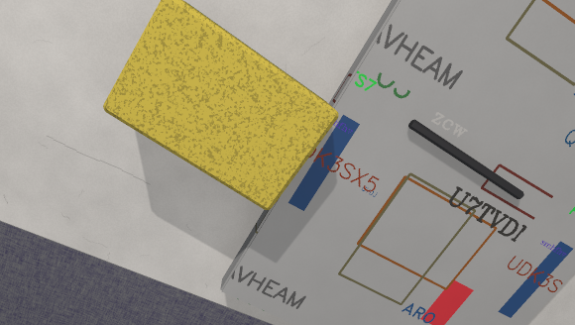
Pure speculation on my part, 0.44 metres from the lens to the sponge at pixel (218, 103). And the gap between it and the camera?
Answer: 0.16 metres.
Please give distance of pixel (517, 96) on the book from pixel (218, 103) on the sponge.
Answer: 0.14 metres.
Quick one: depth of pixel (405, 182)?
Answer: 0.2 metres.
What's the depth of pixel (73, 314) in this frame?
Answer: 1.23 metres.
